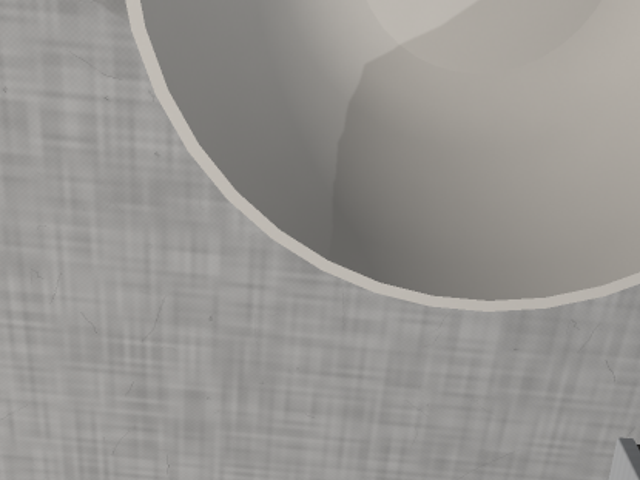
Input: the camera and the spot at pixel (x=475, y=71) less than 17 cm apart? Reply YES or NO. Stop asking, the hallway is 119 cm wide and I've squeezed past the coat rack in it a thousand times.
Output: NO
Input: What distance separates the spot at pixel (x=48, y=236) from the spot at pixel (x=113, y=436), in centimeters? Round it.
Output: It comes to 8 cm.
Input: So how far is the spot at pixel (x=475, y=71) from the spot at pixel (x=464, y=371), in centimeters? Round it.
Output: About 10 cm apart.
